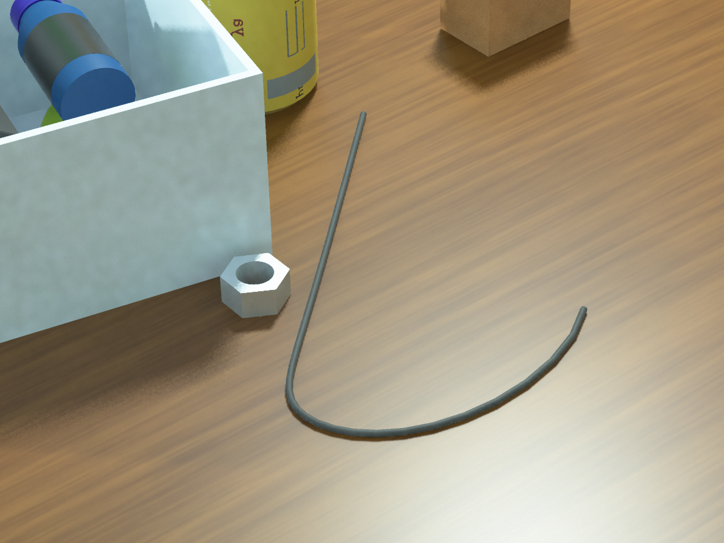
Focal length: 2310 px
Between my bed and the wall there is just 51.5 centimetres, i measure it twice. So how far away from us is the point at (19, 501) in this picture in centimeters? 110.4
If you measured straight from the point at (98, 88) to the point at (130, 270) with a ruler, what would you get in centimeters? 9.9
